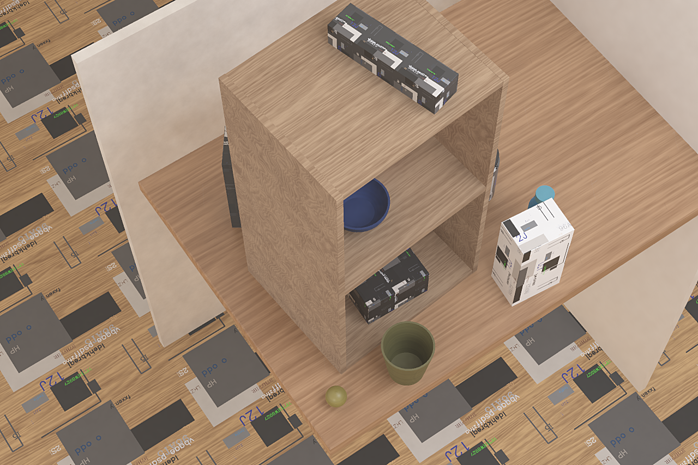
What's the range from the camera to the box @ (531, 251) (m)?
~2.03 m.
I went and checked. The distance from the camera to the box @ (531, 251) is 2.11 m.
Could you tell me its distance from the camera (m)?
2.11 m.
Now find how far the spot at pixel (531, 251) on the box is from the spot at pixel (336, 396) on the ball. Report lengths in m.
~0.39 m.
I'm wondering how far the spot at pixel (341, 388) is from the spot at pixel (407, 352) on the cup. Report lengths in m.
~0.13 m.
